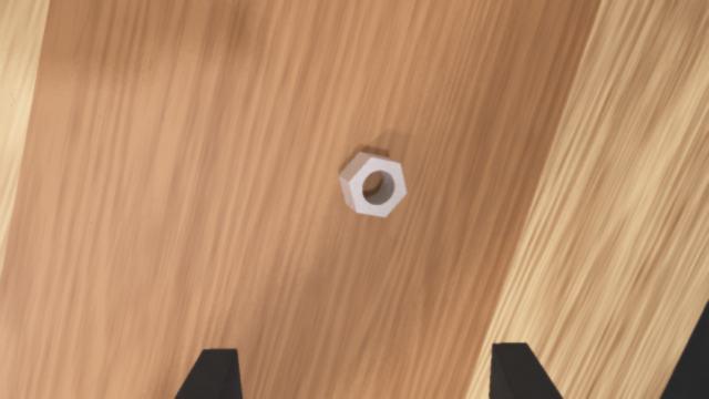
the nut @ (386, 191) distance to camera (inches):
15
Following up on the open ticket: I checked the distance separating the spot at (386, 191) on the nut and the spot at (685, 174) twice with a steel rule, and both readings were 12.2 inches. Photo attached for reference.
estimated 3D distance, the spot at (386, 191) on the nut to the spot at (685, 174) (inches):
12.2
